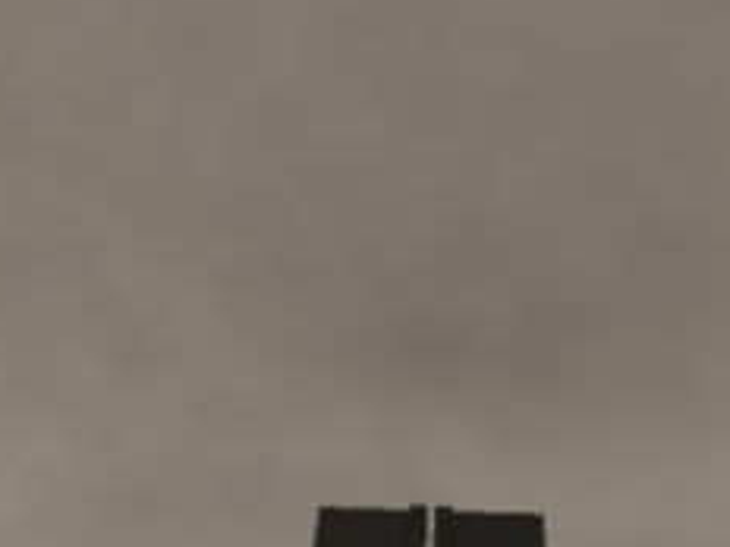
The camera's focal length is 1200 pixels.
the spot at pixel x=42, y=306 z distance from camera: 129 mm
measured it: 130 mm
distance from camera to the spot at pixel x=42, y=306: 130 mm
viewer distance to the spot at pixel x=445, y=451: 147 mm
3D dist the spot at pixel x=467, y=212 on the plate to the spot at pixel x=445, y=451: 46 mm
